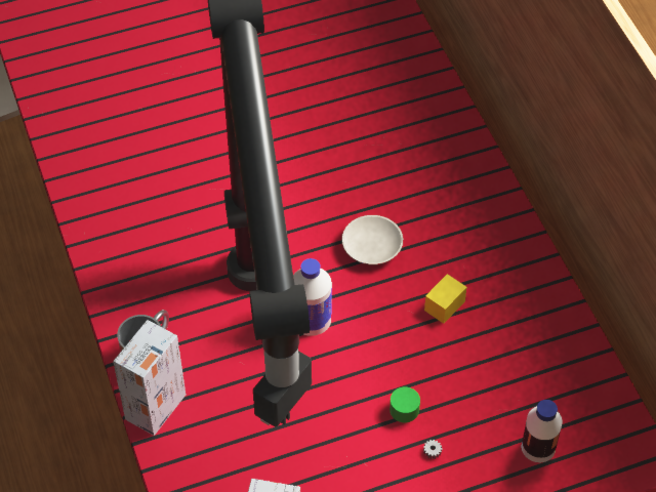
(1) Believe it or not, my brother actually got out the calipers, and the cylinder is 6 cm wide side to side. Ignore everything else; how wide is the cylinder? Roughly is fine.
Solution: 6 cm
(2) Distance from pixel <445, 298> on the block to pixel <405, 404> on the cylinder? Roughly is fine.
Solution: About 26 cm
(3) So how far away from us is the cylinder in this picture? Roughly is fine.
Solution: About 312 cm
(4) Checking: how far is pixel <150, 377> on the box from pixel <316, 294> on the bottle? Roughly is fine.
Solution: About 40 cm
